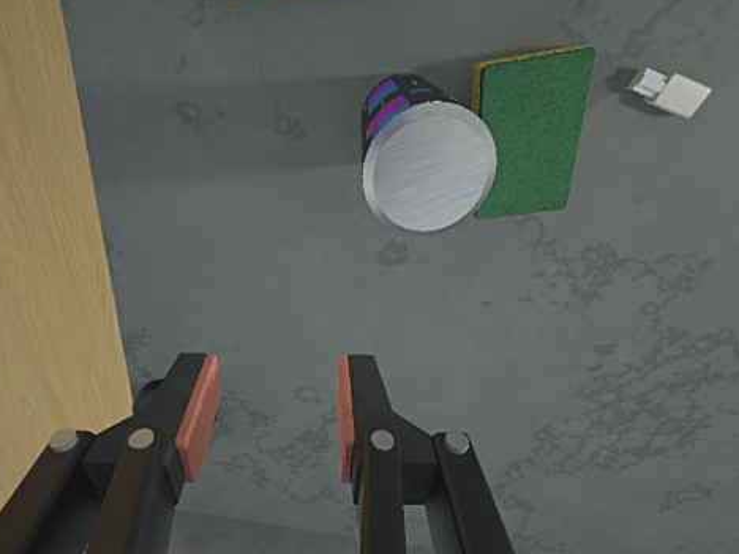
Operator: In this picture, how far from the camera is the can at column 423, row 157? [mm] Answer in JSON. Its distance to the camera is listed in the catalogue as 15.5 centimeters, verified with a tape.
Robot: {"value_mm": 155}
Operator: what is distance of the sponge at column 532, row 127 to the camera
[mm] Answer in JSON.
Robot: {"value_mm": 254}
